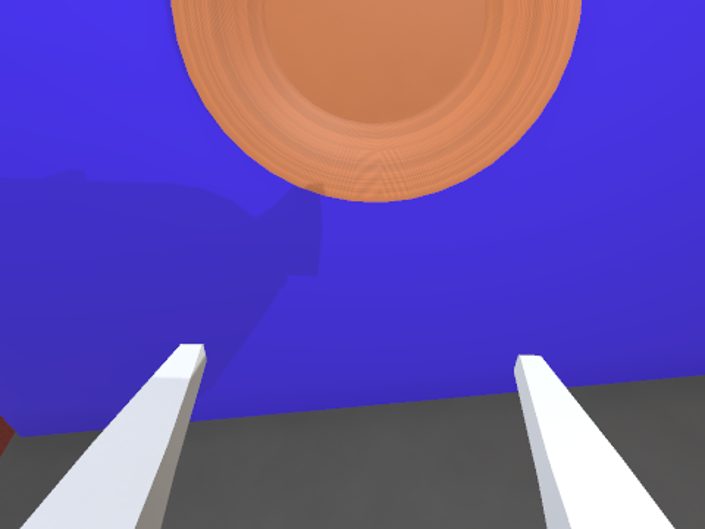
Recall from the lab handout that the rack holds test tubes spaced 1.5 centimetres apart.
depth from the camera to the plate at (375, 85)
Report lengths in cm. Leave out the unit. 35.6
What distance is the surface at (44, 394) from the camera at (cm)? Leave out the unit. 57.5
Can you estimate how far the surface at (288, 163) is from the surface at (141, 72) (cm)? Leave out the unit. 10.9
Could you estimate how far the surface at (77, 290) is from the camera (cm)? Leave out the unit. 48.3
